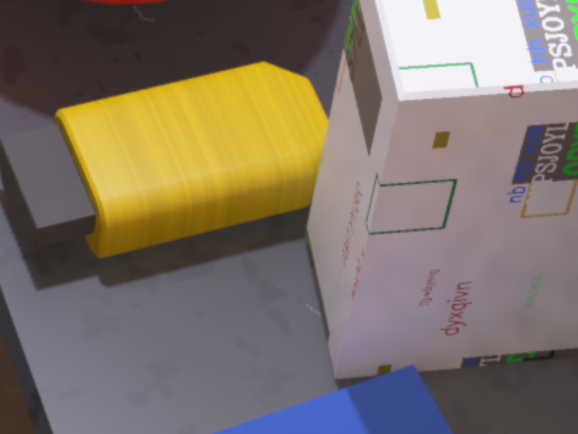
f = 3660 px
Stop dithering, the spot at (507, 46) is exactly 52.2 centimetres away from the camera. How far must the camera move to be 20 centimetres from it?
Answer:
32.2 centimetres
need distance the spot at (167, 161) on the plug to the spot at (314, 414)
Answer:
approximately 4.7 centimetres
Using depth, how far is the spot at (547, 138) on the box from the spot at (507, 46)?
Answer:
approximately 1.6 centimetres
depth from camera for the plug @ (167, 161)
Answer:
approximately 57.7 centimetres
